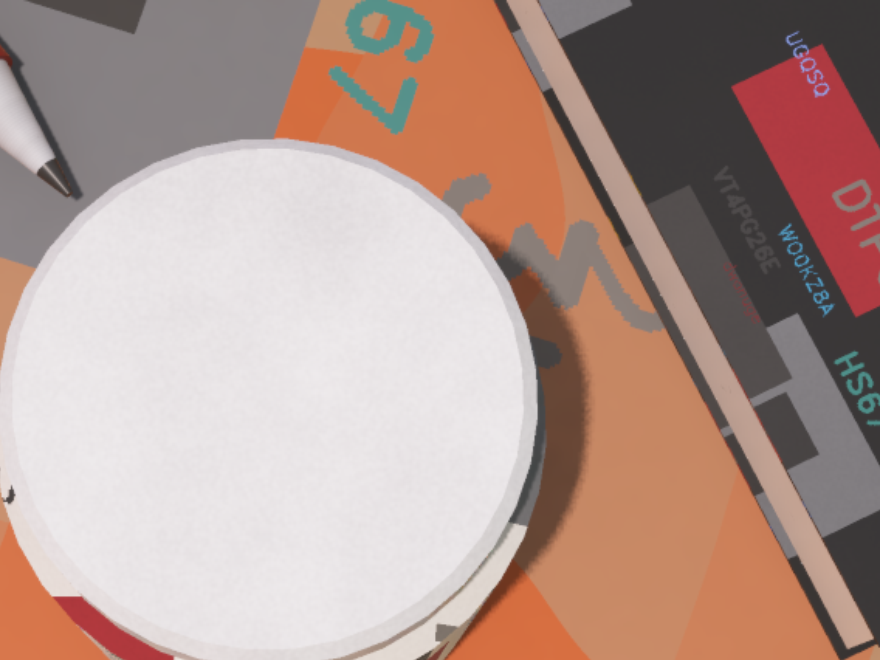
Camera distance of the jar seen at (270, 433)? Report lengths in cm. 28.4
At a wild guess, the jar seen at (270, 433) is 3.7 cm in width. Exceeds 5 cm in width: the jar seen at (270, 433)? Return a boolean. True
